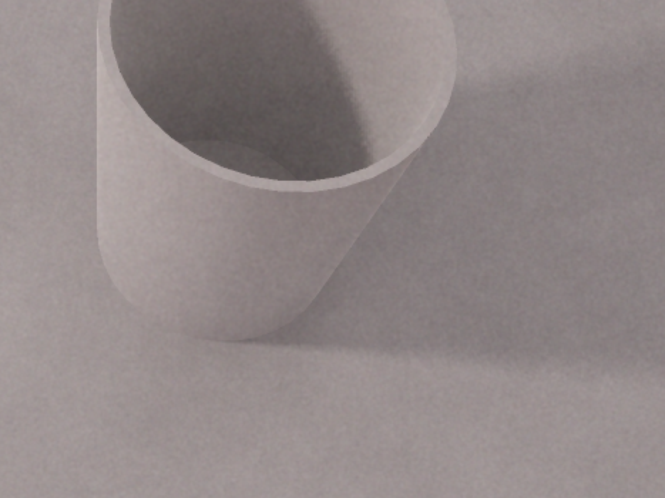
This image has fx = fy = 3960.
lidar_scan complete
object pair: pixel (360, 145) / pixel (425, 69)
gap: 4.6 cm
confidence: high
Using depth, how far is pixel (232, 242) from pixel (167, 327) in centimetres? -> I get 6.5 cm.
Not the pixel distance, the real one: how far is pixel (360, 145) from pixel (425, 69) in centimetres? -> It comes to 4.6 cm.
